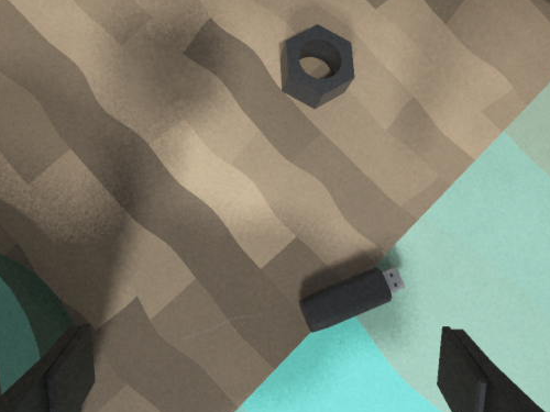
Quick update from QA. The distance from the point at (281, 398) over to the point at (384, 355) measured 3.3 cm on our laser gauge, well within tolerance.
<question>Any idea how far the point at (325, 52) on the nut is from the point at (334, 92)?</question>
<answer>About 1.5 cm.</answer>
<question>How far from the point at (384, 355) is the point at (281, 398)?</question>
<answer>3.3 cm.</answer>
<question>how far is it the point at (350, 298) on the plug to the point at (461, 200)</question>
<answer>About 5.3 cm.</answer>
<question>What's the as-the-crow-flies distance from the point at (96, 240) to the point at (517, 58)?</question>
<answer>About 15.5 cm.</answer>
